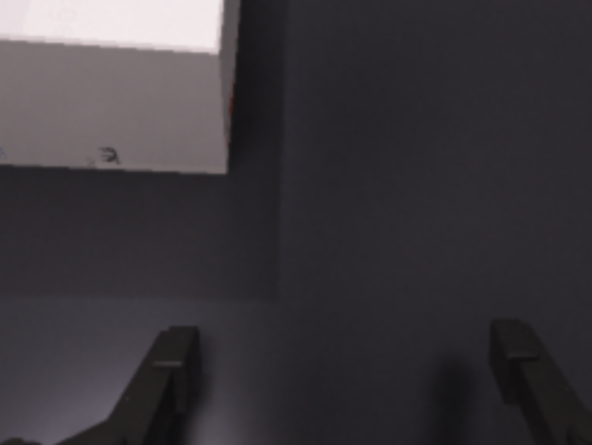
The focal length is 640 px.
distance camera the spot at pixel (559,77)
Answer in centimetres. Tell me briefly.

The camera is separated from the spot at pixel (559,77) by 19.8 centimeters.

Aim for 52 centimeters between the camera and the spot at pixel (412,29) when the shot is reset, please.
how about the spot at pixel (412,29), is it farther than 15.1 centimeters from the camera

yep

